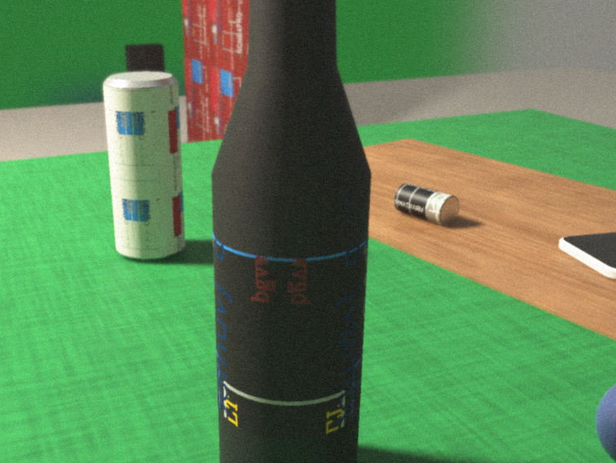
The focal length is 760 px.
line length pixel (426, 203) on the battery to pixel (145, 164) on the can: 24.1 centimetres
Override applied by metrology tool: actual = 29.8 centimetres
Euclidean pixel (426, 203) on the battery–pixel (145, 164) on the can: 29.8 centimetres
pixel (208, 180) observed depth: 95.9 centimetres
